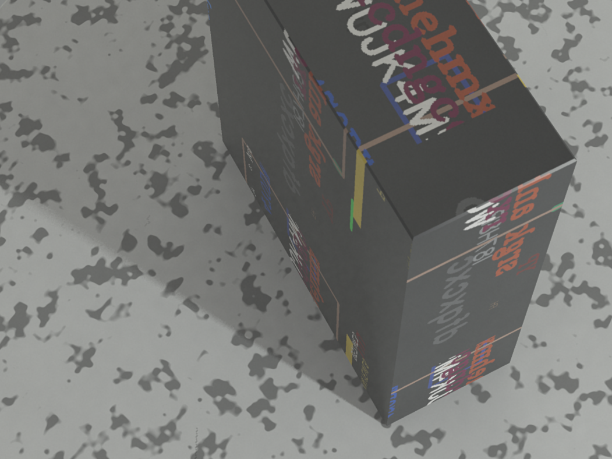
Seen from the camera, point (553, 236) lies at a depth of 70.7 cm.
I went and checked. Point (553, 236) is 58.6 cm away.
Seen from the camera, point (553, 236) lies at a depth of 58.6 cm.
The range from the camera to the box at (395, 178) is 41.6 cm.
